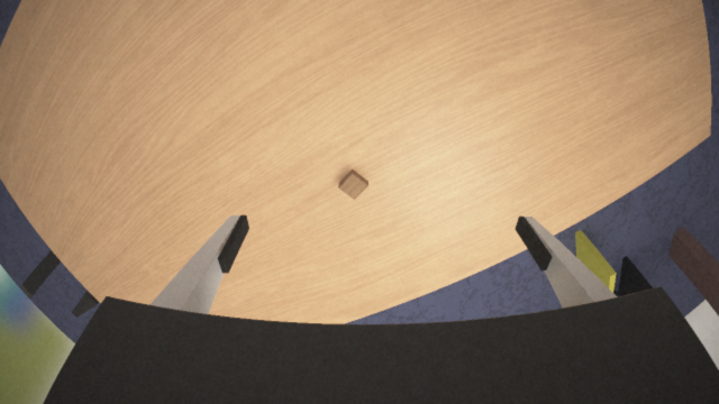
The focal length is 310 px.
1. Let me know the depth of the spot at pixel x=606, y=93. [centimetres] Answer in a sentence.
That's 34.7 centimeters.
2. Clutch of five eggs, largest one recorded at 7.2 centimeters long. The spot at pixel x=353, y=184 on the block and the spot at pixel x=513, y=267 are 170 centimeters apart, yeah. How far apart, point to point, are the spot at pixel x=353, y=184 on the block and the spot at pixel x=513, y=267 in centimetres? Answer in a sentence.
It's 170 centimeters.
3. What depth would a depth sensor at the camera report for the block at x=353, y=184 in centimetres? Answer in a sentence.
The camera is 41.2 centimeters from the block at x=353, y=184.
